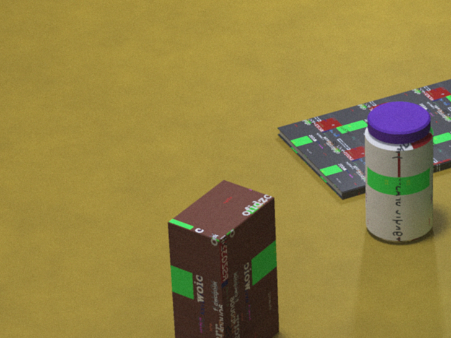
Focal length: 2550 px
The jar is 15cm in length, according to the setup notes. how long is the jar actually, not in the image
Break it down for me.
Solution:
Real size = 15.0 cm, as given
No estimate is needed, so the answer is 15.0 cm.
